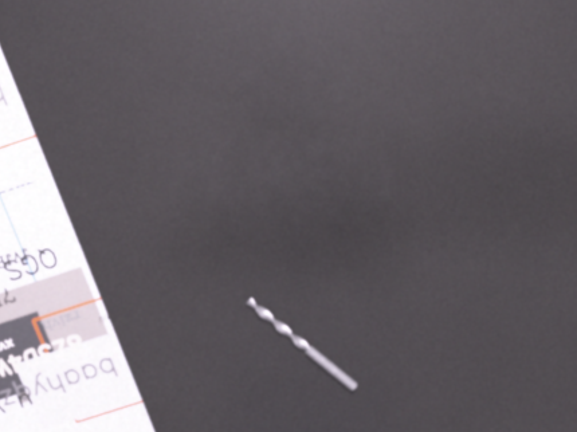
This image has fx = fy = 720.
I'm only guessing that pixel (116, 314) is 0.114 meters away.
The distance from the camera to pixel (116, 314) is 0.245 meters.
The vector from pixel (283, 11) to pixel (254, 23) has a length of 0.01 meters.
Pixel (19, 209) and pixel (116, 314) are 0.047 meters apart.
